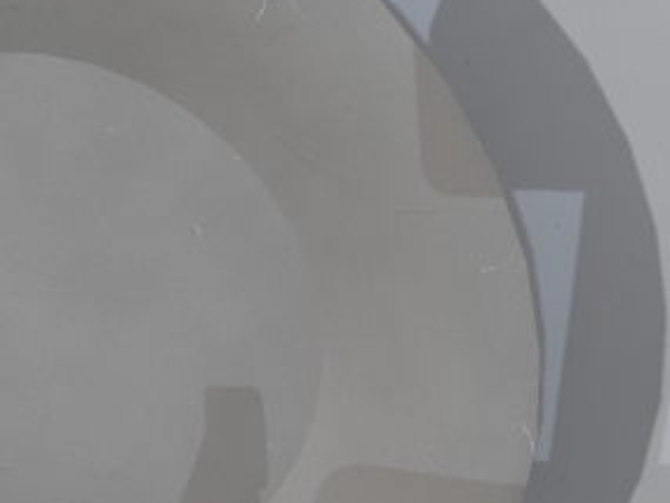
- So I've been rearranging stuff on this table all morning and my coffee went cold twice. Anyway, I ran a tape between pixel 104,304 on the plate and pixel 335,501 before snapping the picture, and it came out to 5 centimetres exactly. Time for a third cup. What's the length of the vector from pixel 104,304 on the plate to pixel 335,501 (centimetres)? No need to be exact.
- 5 centimetres
